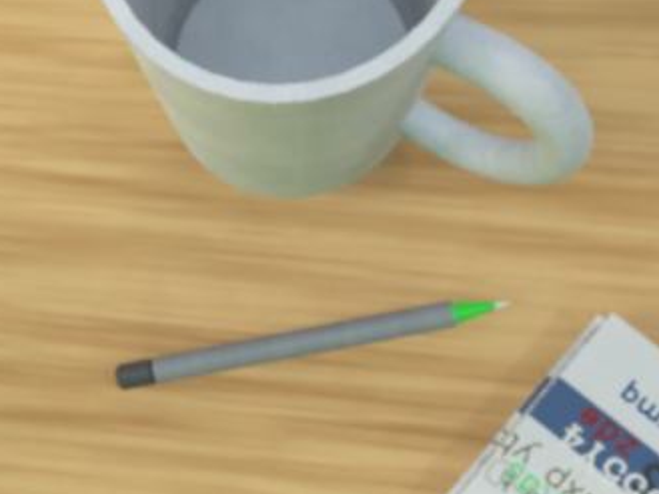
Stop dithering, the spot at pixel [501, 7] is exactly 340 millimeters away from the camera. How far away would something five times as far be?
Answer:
1700 millimeters
